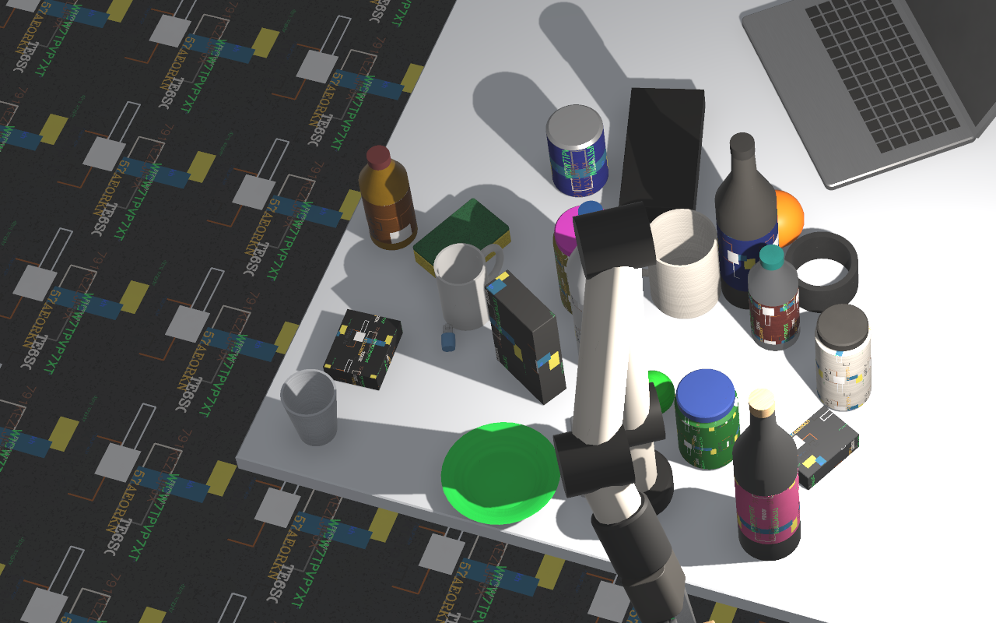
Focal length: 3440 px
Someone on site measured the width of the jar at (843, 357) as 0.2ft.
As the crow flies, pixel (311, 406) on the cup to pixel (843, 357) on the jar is 2ft.
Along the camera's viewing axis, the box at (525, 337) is 12.6ft out.
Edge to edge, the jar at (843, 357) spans 0.2ft.
